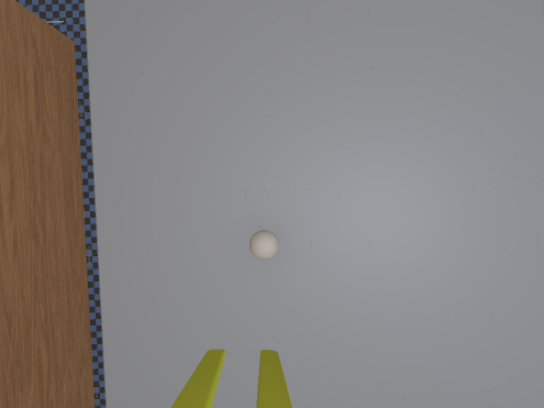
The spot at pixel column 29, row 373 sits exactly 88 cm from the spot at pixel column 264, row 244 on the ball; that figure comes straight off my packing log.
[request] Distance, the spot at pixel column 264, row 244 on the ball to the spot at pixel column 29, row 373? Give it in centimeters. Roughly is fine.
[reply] 88 cm.
